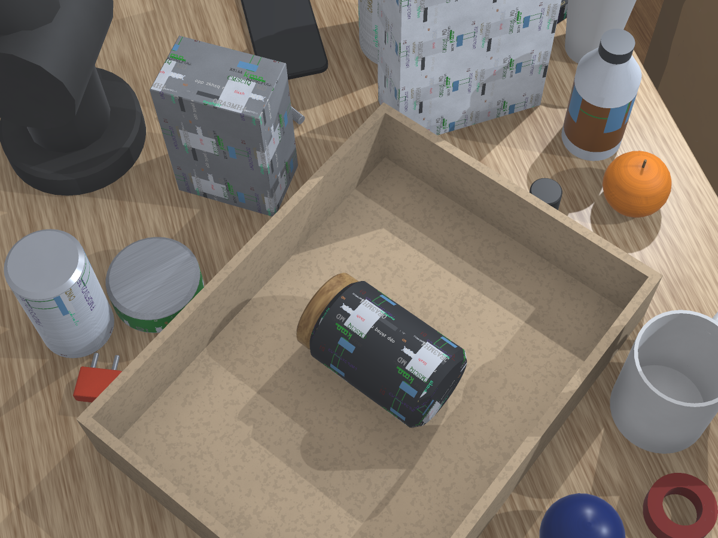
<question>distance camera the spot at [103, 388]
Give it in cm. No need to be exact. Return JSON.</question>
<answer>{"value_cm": 96}</answer>
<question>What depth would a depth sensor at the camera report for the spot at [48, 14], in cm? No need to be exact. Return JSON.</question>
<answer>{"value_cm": 93}</answer>
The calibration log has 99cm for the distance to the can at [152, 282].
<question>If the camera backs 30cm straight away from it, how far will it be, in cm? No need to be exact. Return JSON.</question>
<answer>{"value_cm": 129}</answer>
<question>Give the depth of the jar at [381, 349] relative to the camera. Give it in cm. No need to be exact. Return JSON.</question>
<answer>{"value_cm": 90}</answer>
